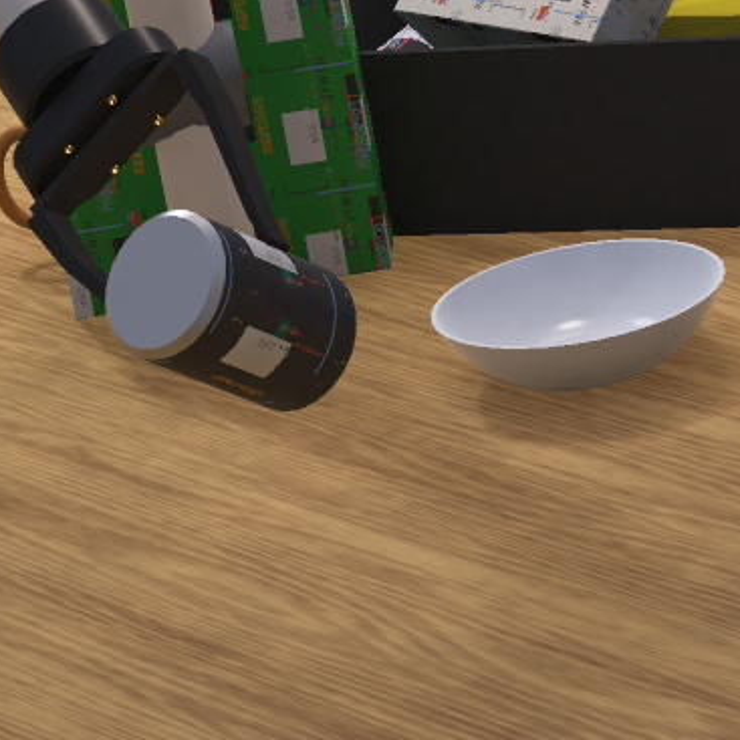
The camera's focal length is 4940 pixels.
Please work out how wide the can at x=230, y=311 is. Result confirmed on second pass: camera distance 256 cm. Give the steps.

Depth ≈ 256.0 cm (given)
Endpoints: (204, 381), (259, 240)
Size in pixels = √((259 - 204)² + (381 - 240)²) = 151 px
True size = depth · size in pixels / focal length = 256.0 · 151 / 4940 = 7.8 cm
